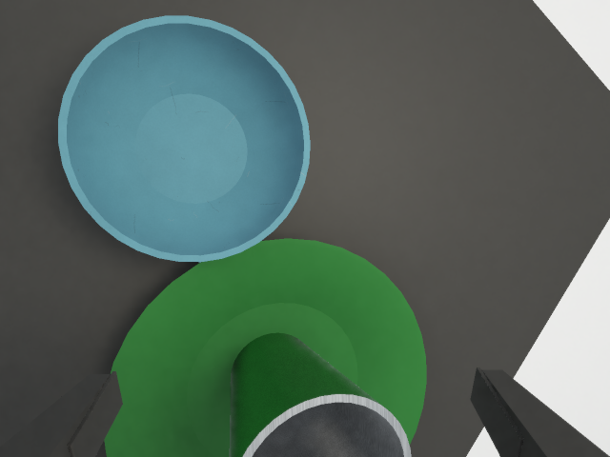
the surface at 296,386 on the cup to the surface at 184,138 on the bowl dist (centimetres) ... 13
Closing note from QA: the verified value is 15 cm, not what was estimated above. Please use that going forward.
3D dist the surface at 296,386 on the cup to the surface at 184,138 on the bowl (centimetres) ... 15
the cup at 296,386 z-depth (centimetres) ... 17
